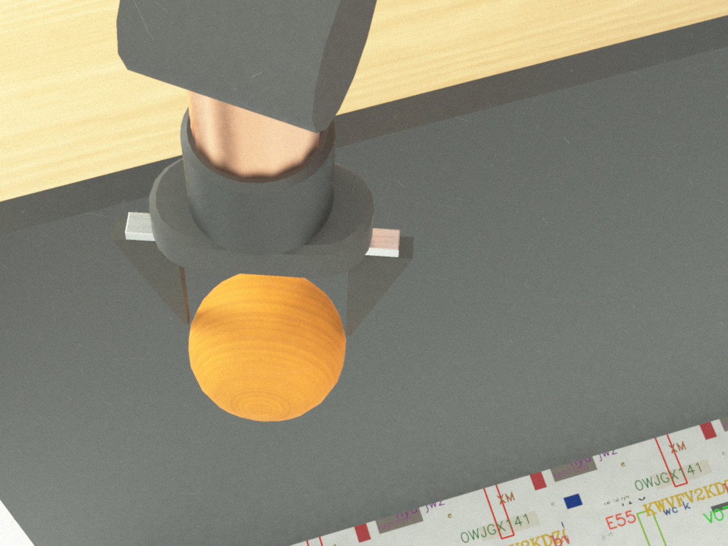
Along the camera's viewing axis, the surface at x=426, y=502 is 152 cm out.
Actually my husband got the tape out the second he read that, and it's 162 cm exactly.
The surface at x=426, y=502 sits 162 cm from the camera.
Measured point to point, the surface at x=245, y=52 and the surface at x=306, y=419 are 73 cm apart.
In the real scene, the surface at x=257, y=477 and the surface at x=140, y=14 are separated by 85 cm, point to point.
